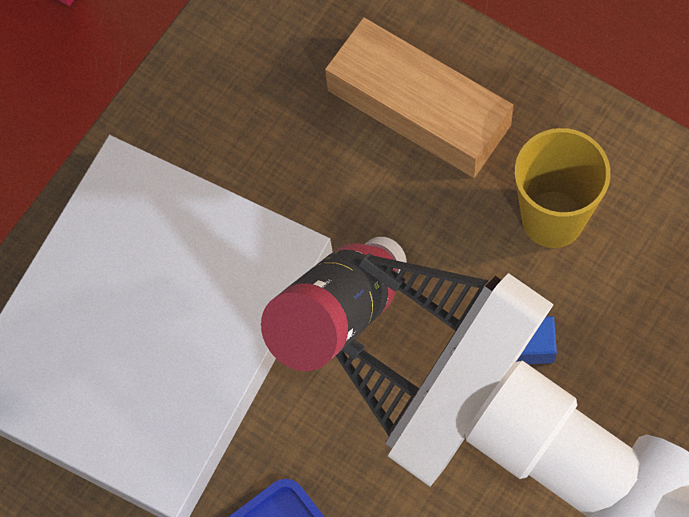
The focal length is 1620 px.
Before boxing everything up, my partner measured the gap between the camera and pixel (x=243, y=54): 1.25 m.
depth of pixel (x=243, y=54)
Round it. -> It's 1.25 m, as stated.
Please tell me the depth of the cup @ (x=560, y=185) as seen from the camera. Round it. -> Depth: 1.18 m.
